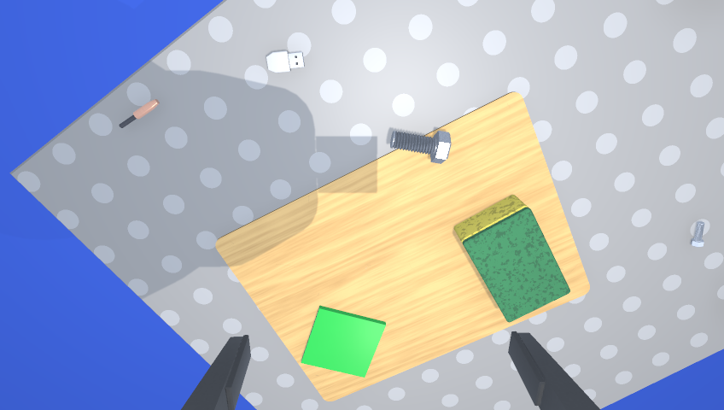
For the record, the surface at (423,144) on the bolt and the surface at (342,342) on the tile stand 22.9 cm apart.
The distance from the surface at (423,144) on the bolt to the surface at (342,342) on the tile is 22.9 cm.
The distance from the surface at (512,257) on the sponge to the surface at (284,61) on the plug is 26.3 cm.
